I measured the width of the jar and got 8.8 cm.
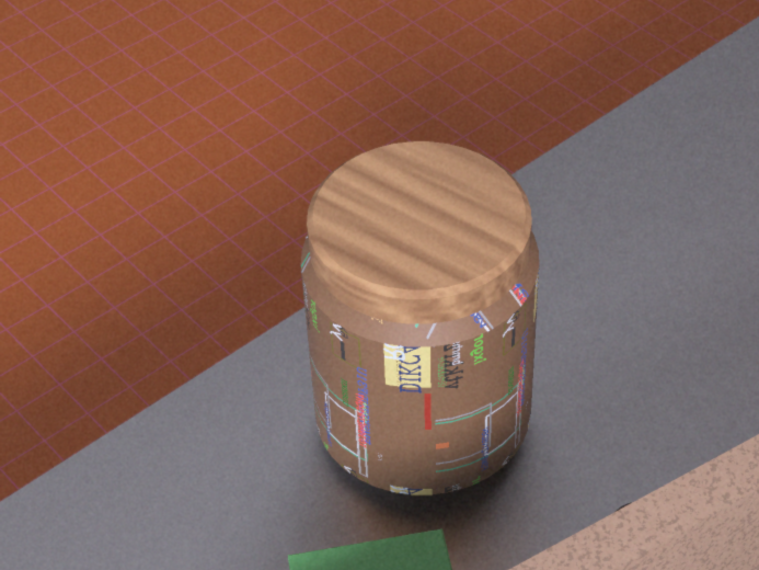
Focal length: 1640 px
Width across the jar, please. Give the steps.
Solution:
True span ≈ 8.8 cm (your figure)
No estimate is needed, so the answer is 8.8 cm.
